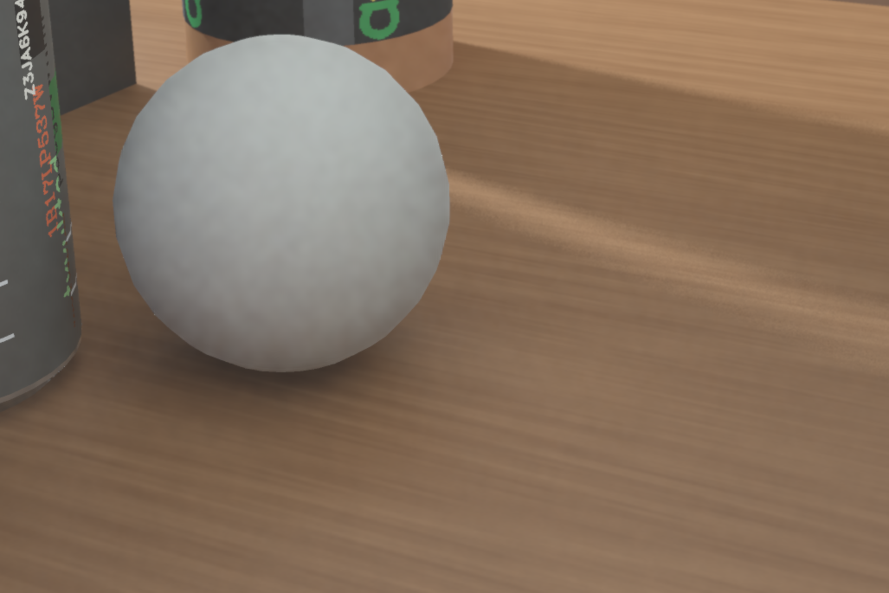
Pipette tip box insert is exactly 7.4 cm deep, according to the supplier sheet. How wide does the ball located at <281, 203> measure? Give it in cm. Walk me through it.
Depth ≈ 28.8 cm
Endpoints: (162, 85), (399, 321)
Size in pixels = sqrt((399 - 162)^2 + (321 - 85)^2) = 334 px
Focal length ≈ 1760 px
Actual size = depth * size in pixels / focal length = 28.8 * 334 / 1760 = 5.5 cm
